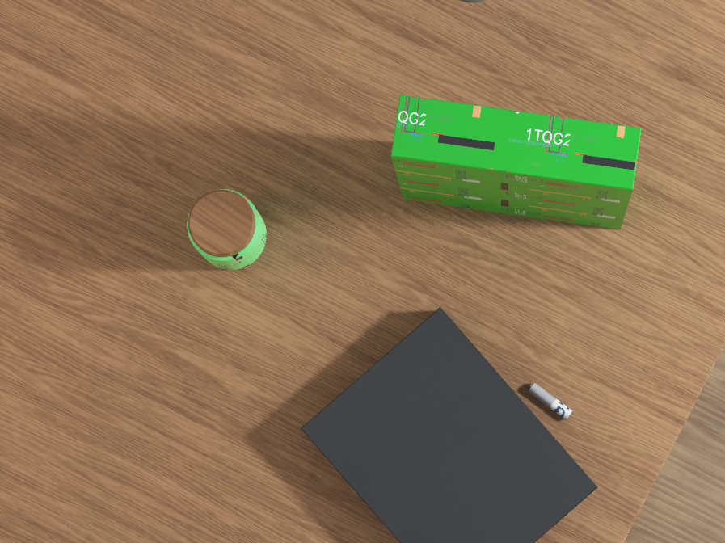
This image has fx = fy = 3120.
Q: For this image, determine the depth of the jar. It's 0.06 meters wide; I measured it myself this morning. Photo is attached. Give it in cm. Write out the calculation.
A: Real size = 6.0 cm (from the question)
Opposite edges: (199, 252), (254, 206)
Apparent size = sqrt((254 - 199)^2 + (252 - 206)^2) = 72 px
Distance from the camera = focal length * real size / apparent size = 3120 * 6.0 / 72 = 260.0 cm
